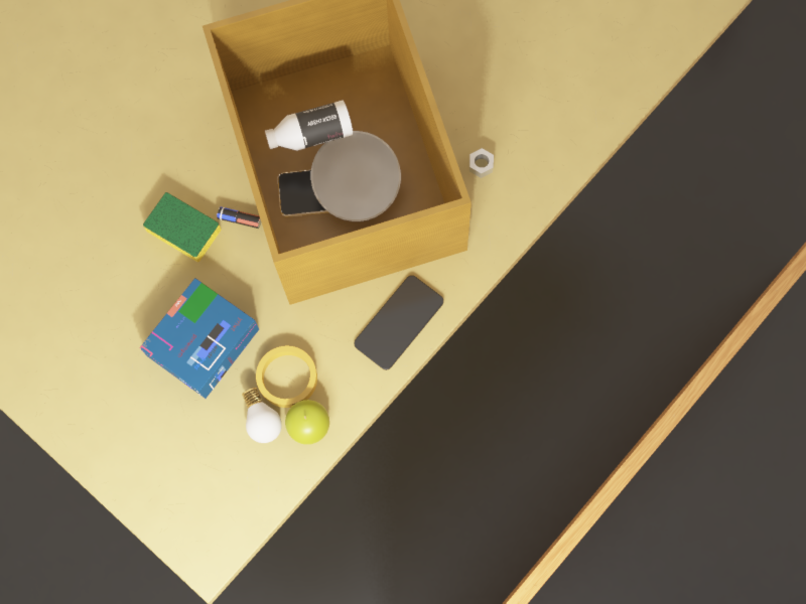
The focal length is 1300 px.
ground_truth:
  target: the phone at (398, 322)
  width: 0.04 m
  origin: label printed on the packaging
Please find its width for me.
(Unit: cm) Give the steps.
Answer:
Real span ≈ 4.0 cm (as stated)
So the width is 4.0 cm.
